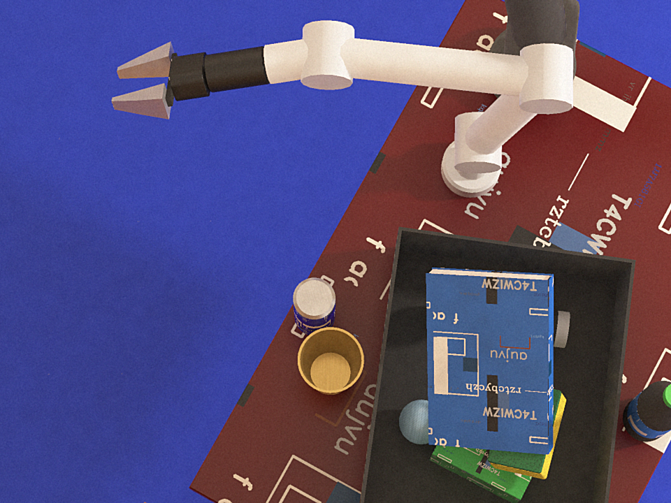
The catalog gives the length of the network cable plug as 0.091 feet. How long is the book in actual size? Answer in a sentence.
The longest visible dimension of the book is 0.7 feet.
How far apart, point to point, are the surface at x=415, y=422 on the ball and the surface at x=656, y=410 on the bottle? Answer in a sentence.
The segment joining the surface at x=415, y=422 on the ball and the surface at x=656, y=410 on the bottle has a length of 1 foot.
